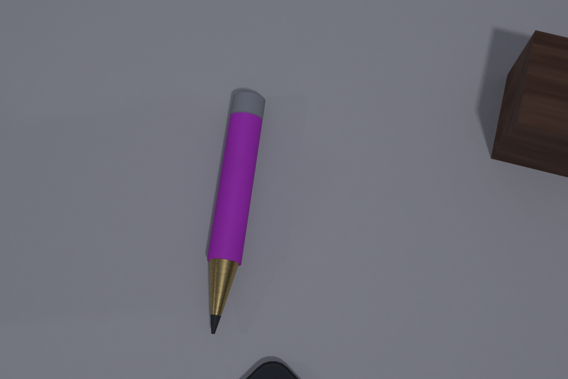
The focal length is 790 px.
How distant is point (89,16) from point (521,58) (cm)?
Roughly 25.4 cm in a straight line.
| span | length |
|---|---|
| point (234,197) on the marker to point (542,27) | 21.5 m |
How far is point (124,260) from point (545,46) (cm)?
They're about 25.2 cm apart.
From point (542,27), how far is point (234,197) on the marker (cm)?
It looks closer to 21.5 cm, so I'd double-check that 21.5 m.
